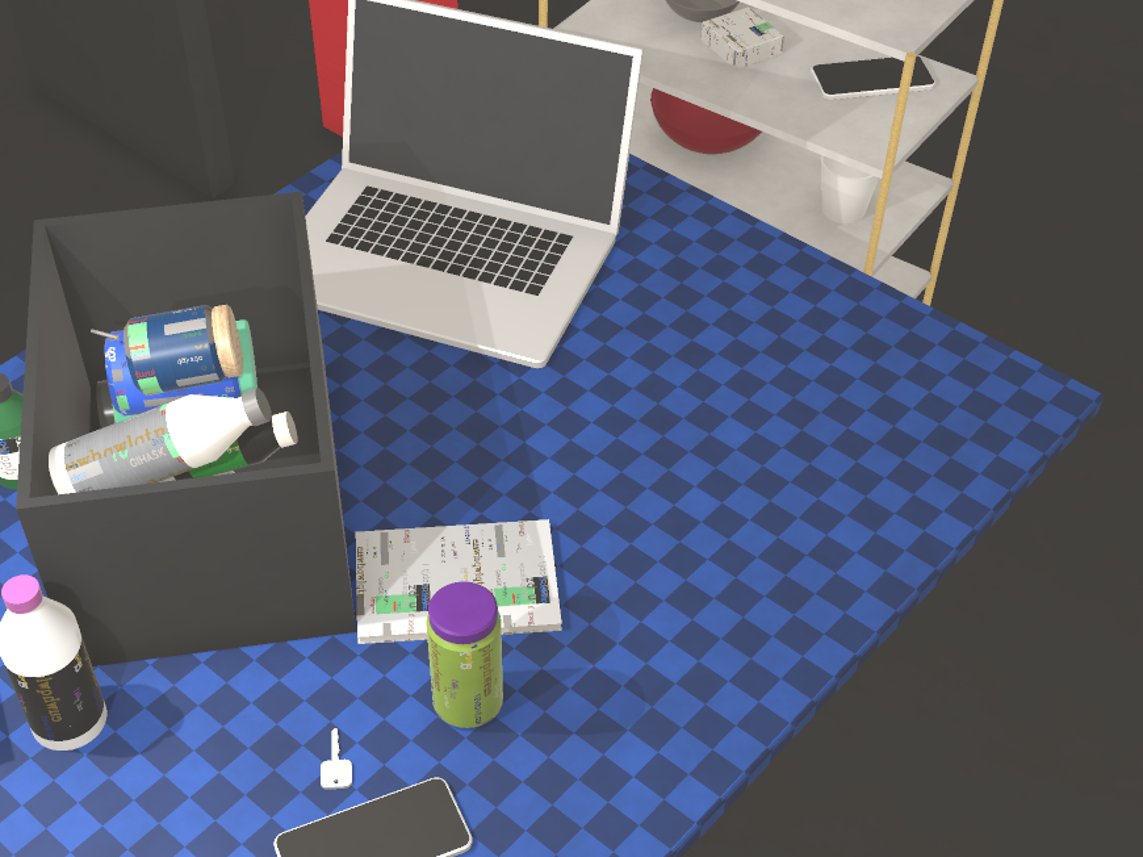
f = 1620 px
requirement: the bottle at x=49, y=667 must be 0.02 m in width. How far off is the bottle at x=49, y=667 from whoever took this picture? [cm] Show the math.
Real span ~ 6.5 cm
Edge pixels: (9, 677), (84, 647)
Apparent span = sqrt((84 - 9)**2 + (677 - 647)**2) = 81 px
Depth = focal length * real span / apparent span = 1620 * 6.5 / 81 = 130.0 cm
